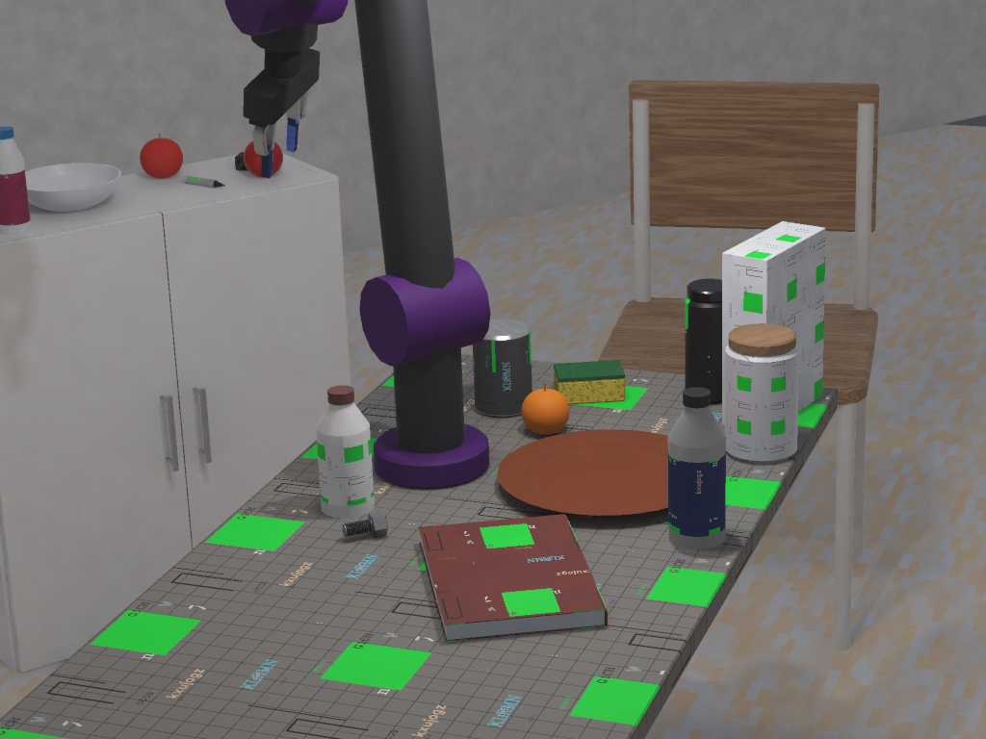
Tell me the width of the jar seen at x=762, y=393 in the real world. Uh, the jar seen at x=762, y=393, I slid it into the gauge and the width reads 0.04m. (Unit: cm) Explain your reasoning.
Physical size ≈ 4.0 cm, as given
There's nothing to calculate: the width is 4.0 cm.
